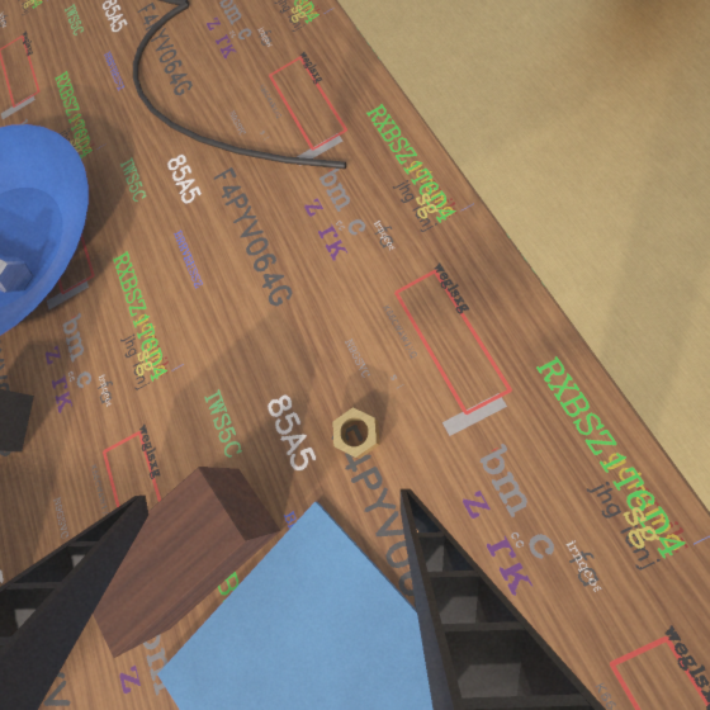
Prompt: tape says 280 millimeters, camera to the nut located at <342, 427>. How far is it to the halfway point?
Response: That would be 140 millimeters.

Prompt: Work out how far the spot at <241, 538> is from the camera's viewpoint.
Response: 234 millimeters from the camera.

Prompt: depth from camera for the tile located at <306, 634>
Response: That's 257 millimeters.

